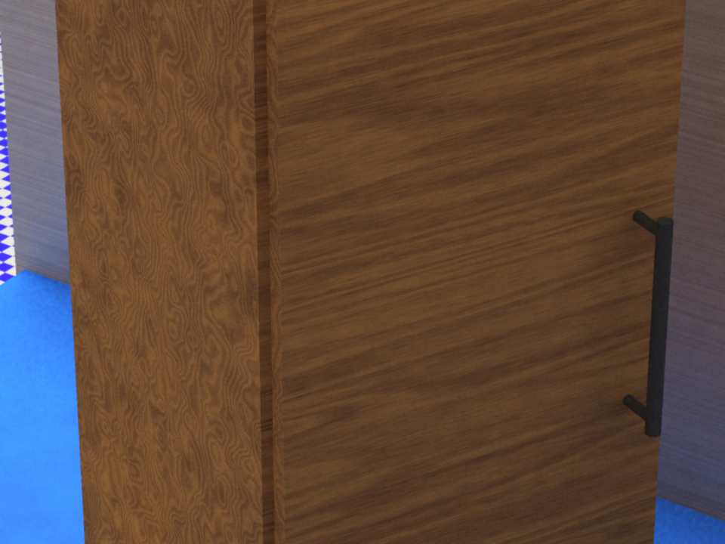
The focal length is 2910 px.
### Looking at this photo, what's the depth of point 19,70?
Roughly 2.54 meters from the viewpoint.

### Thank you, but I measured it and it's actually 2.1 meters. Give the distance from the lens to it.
According to the information above, 2.1 meters.

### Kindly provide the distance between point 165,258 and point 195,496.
0.14 meters

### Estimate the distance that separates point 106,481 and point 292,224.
0.34 meters

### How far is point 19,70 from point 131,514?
I get 0.51 meters.

